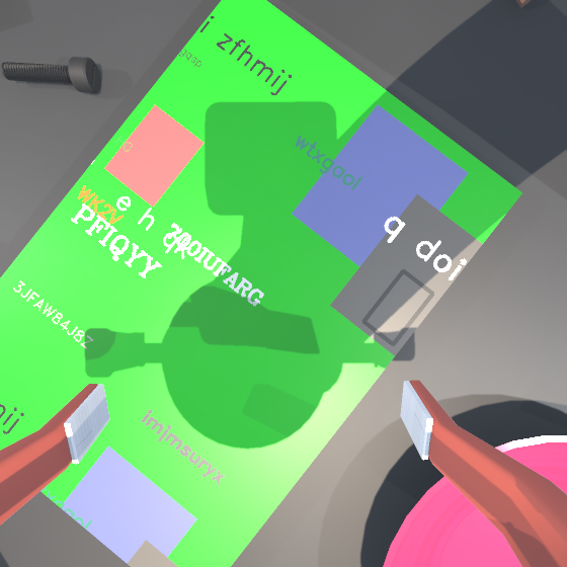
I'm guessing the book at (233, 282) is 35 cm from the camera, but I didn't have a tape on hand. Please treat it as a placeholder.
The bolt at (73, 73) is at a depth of 16.5 cm.
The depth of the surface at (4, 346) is 16.1 cm.
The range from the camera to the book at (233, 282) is 15.9 cm.
